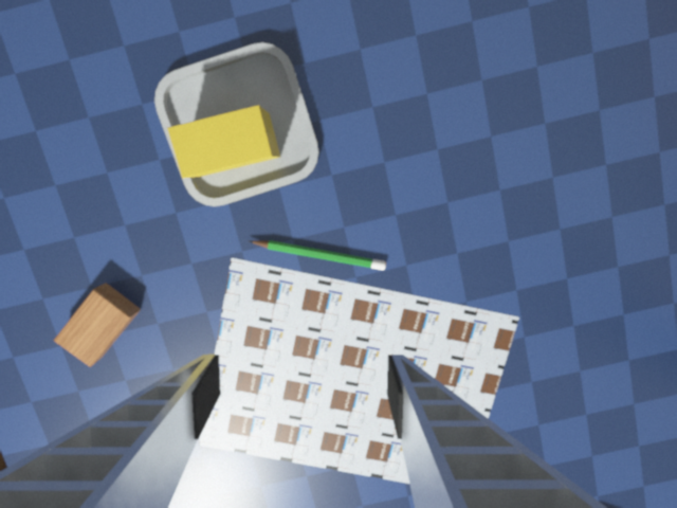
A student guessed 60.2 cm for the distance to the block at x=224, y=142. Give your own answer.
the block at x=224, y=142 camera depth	36.1 cm.
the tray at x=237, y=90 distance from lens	41.2 cm.
